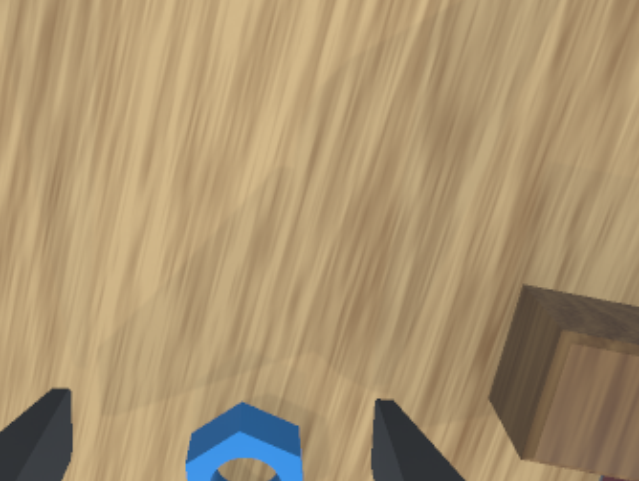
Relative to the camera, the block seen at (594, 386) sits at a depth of 11.8 cm.
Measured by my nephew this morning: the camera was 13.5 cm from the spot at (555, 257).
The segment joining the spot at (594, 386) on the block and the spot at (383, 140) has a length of 4.8 cm.
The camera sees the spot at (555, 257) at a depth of 13.5 cm.
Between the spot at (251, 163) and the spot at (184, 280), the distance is 2.3 cm.
